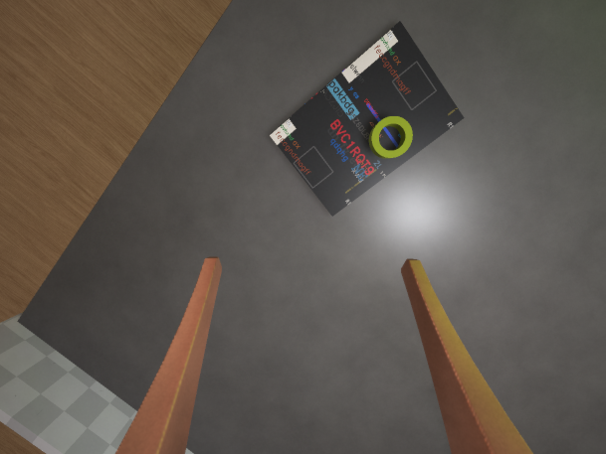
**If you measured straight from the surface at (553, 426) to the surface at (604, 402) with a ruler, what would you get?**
8.2 cm

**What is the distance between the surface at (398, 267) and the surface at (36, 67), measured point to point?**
154.3 cm

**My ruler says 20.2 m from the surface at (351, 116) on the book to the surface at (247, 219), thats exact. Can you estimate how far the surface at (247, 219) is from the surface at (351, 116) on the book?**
It looks closer to 20.2 cm, so I'd double-check that 20.2 m.

